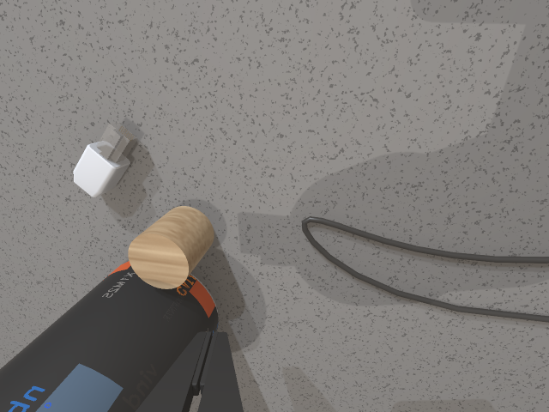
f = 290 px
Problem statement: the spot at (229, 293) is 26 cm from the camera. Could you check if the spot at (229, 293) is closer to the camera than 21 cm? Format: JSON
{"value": false}
